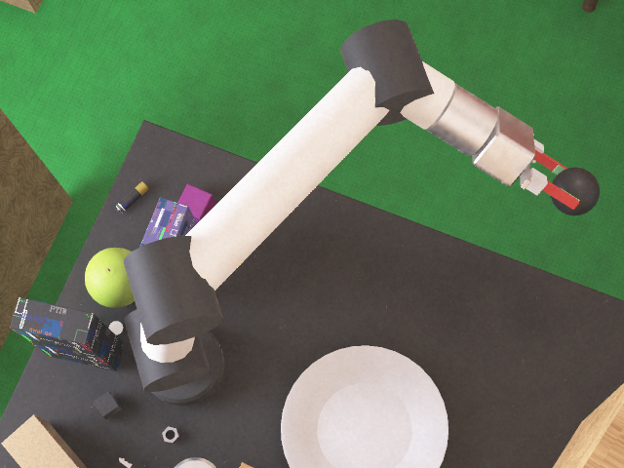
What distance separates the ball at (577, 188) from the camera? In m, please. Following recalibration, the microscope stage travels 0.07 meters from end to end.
It's roughly 1.43 meters from the lens.

